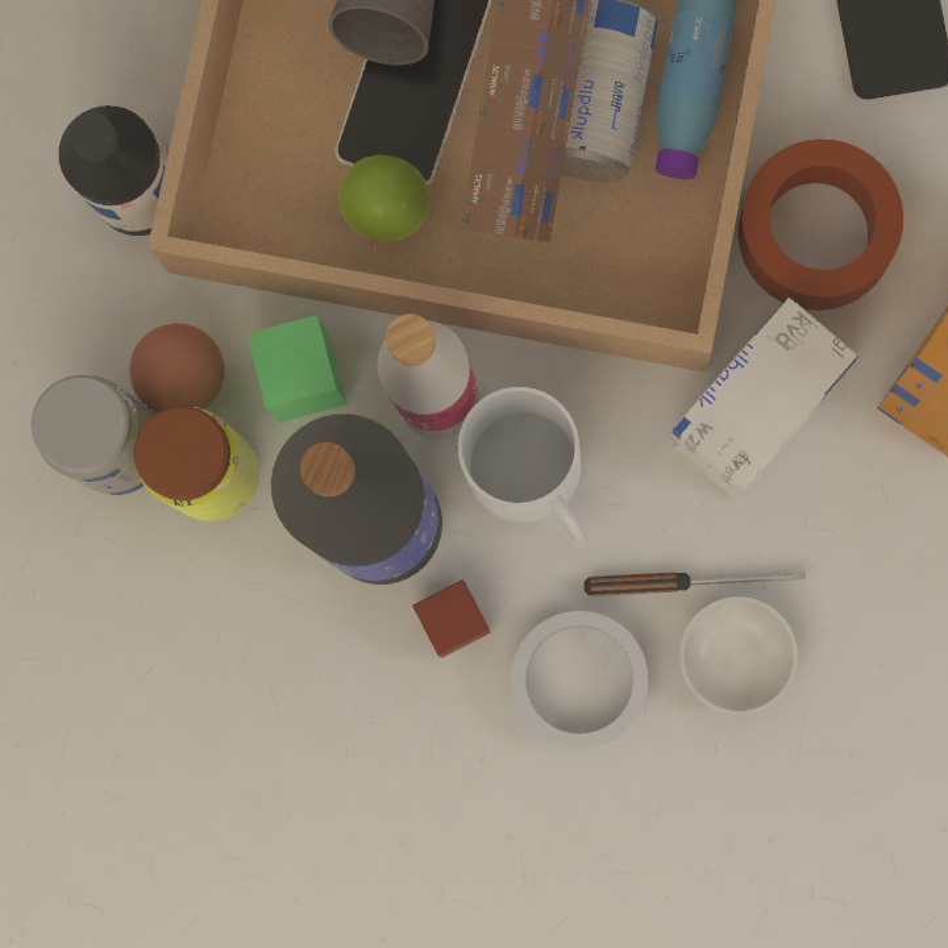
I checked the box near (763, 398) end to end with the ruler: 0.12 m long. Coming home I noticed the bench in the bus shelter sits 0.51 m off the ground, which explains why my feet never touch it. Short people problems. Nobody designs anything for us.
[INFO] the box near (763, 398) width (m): 0.06
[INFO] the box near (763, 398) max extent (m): 0.12
